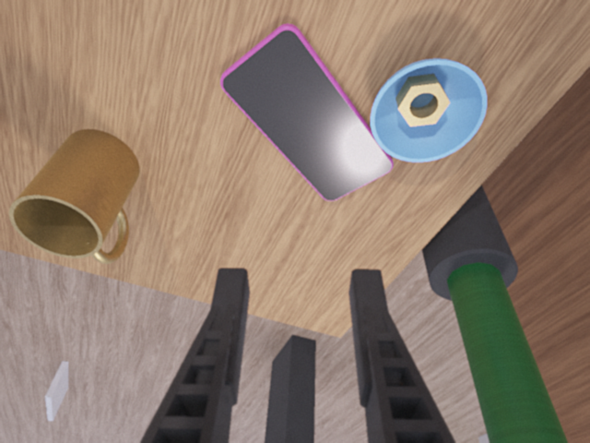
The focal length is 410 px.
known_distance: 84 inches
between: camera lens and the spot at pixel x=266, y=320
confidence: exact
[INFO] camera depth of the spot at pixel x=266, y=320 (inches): 84
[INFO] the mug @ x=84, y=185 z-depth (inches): 13
